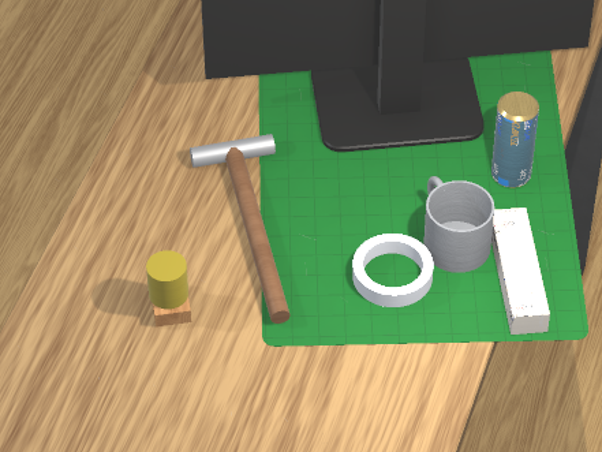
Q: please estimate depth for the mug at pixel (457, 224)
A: 2.78m
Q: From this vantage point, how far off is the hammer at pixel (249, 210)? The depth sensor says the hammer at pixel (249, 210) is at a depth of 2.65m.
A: 2.65m
